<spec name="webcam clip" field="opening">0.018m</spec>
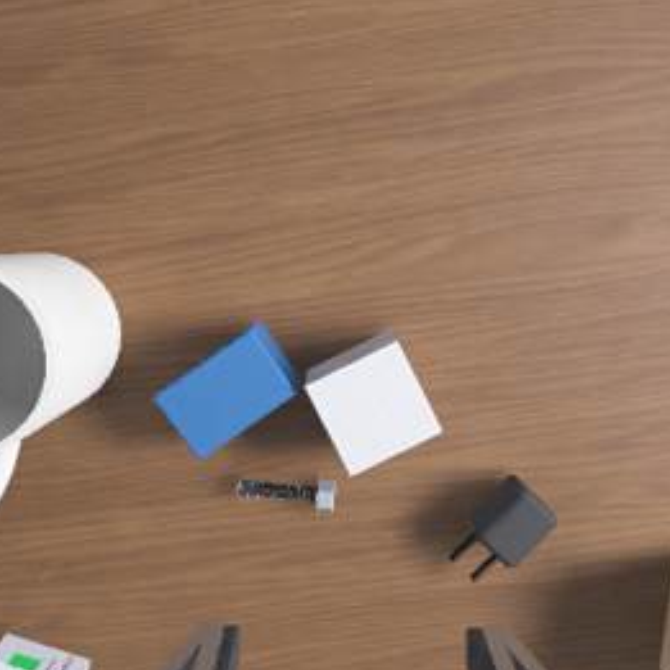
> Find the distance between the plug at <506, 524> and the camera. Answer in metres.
0.342
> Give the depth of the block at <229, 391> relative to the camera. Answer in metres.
0.327
